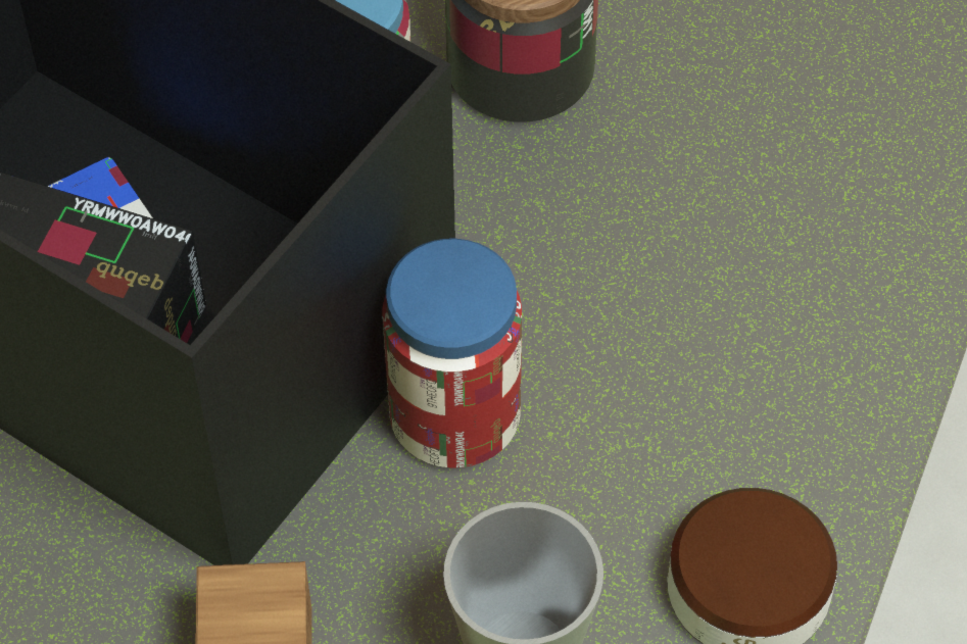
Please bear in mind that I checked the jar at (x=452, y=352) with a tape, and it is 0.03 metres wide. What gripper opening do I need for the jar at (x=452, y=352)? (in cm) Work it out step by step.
Actual size = 3.0 cm (from the question)
No estimate is needed, so the answer is 3.0 cm.
